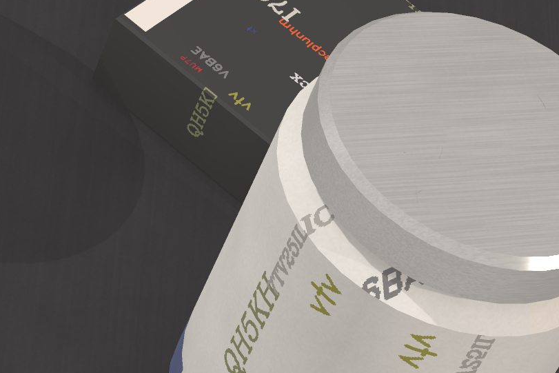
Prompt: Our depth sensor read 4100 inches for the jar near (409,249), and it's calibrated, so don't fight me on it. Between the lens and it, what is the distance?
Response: It looks closer to 22.6 inches, so I'd double-check that 4100 inches.

